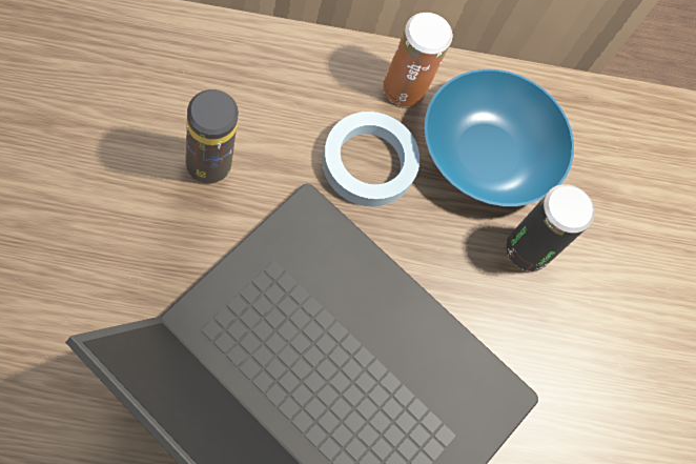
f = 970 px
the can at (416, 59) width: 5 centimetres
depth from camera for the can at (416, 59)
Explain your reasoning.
Real size = 5.0 cm (your figure)
Opposite edges: (397, 50), (436, 70)
Size in pixels = √((436 − 397)² + (70 − 50)²) = 44 px
Depth = focal length × real size ÷ size in pixels = 970 × 5.0 ÷ 44 = 110.2 cm
